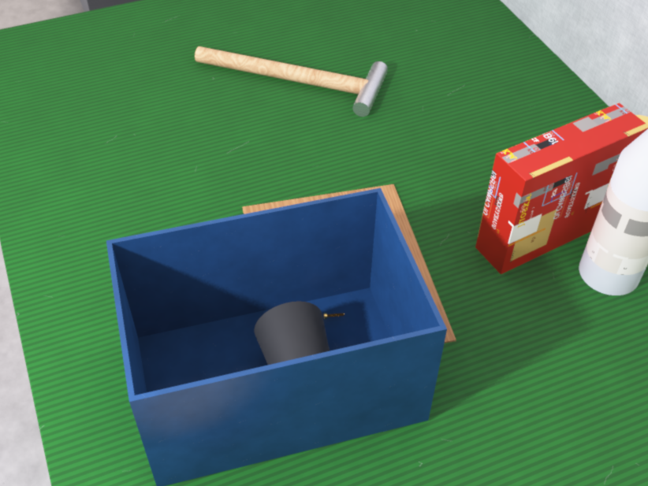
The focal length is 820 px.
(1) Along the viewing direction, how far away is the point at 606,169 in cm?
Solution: 100.6 centimeters
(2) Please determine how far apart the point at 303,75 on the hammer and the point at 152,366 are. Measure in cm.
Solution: 56.4 centimeters
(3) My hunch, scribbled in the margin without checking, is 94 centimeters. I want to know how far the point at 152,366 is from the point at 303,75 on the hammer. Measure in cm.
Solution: 56.4 centimeters
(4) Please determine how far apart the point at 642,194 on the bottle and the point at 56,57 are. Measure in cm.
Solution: 94.7 centimeters
